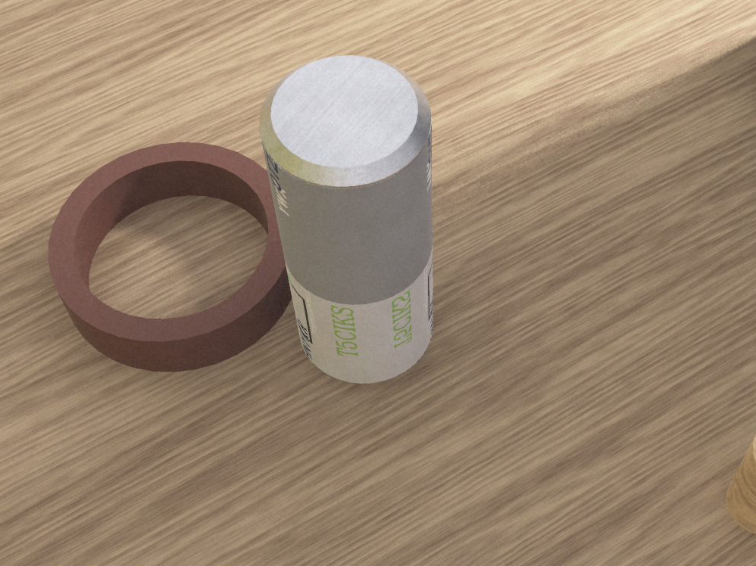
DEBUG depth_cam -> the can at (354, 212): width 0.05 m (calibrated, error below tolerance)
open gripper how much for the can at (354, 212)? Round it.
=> 0.05 m
